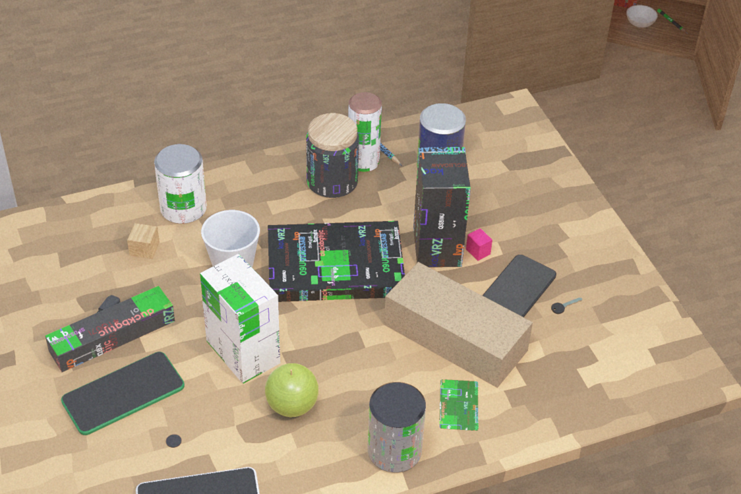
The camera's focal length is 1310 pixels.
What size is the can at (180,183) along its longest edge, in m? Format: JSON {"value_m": 0.13}
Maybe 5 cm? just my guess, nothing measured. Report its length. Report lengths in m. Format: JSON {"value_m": 0.13}
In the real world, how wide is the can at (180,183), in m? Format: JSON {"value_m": 0.07}
